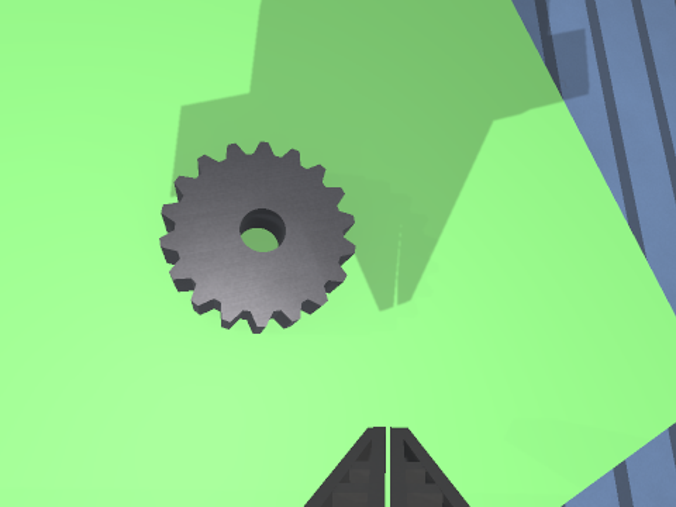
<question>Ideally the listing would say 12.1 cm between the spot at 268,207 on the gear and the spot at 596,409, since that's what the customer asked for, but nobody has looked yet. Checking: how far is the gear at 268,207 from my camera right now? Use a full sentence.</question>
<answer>Seen from the camera, the gear at 268,207 lies at a depth of 13.6 cm.</answer>
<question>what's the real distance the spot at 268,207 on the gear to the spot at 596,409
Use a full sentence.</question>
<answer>As the crow flies, the spot at 268,207 on the gear to the spot at 596,409 is 12.3 cm.</answer>
